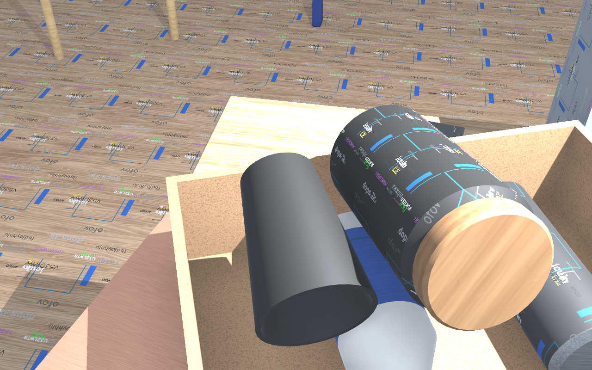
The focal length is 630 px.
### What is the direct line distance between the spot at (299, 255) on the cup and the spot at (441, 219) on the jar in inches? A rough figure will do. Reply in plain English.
My estimate is 3 inches.

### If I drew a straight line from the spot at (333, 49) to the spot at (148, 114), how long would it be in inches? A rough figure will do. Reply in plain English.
Somewhere around 26 inches.

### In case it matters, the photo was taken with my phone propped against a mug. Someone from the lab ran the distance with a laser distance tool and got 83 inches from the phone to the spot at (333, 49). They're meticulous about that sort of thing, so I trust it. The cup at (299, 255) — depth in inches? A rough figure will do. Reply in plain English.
12 inches from the camera.

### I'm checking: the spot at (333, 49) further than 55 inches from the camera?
yes

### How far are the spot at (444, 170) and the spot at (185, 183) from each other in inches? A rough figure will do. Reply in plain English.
It comes to 7 inches.

